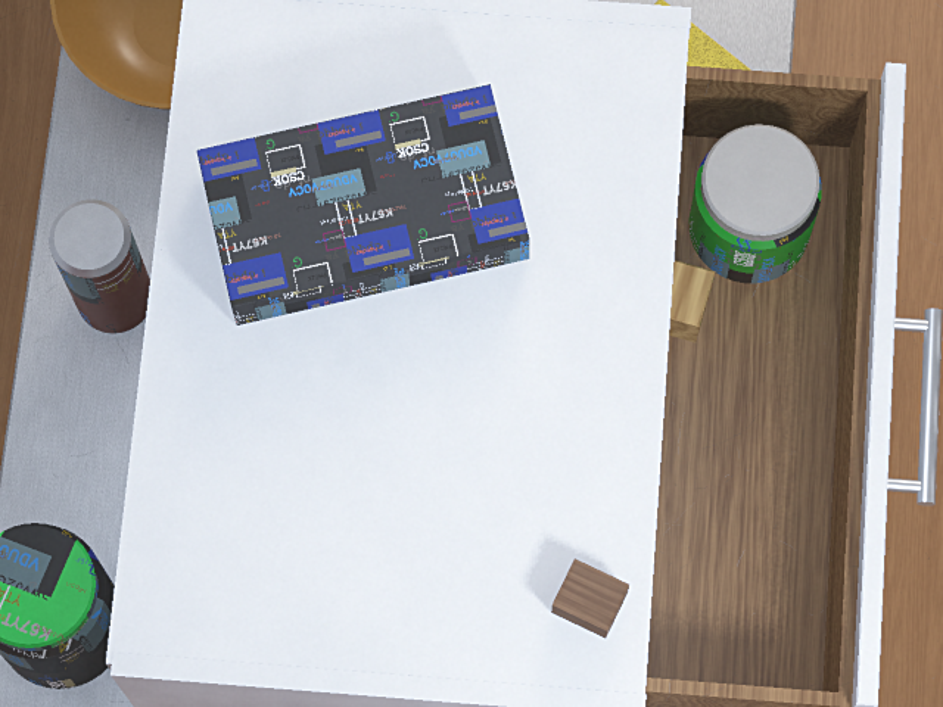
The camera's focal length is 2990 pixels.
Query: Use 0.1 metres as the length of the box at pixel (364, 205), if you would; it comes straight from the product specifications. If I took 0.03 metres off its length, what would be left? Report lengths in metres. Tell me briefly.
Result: It works out to 0.07 metres.
